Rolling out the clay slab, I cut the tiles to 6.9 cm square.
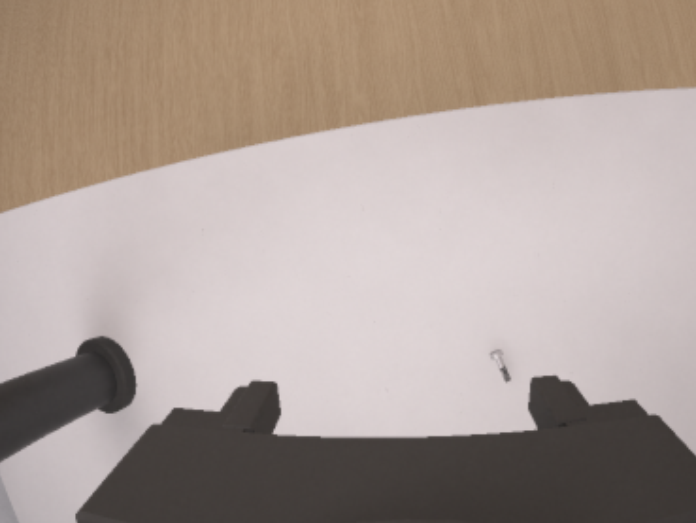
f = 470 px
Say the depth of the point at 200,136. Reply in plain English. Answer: I'd estimate 151.2 cm.
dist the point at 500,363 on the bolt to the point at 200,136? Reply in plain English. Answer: Around 139.5 cm, point to point.
